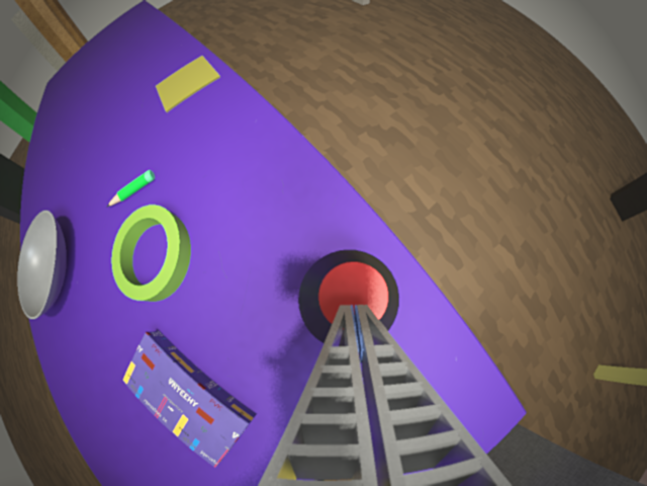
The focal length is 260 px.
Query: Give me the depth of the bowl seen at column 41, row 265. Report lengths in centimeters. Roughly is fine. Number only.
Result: 25
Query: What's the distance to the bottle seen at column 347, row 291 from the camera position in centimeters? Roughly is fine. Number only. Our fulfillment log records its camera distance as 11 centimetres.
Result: 11
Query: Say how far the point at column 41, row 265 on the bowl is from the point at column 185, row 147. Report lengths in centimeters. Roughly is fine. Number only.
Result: 36
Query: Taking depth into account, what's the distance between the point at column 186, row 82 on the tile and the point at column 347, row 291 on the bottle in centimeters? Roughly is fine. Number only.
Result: 43
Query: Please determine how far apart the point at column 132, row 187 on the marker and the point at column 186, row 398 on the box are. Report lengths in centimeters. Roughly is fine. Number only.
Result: 26
